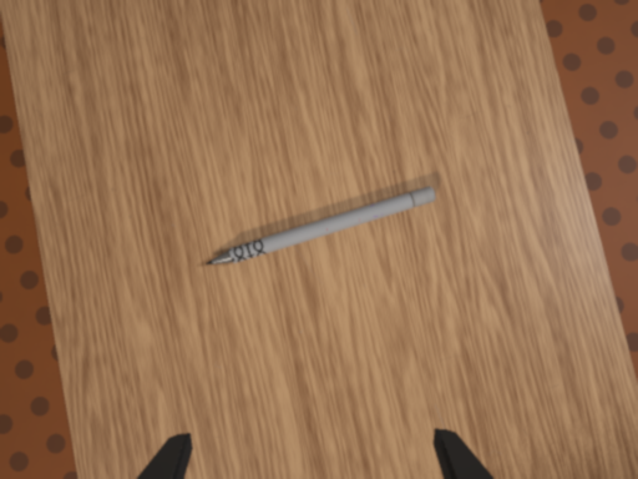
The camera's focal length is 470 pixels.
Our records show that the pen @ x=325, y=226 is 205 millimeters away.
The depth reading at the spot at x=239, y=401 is 207 millimeters.
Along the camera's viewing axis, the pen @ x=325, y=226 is 205 millimeters out.
